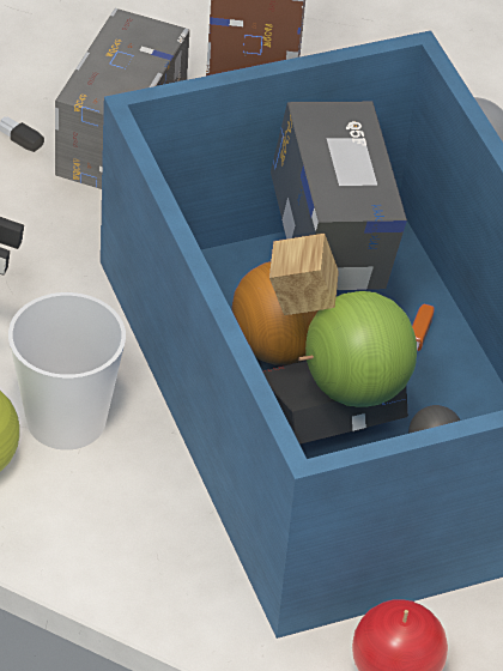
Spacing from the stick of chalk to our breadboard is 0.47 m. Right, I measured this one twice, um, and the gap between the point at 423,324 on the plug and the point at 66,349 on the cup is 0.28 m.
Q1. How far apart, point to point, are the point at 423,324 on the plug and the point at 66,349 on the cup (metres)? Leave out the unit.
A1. 0.28

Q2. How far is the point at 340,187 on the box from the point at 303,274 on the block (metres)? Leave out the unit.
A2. 0.1

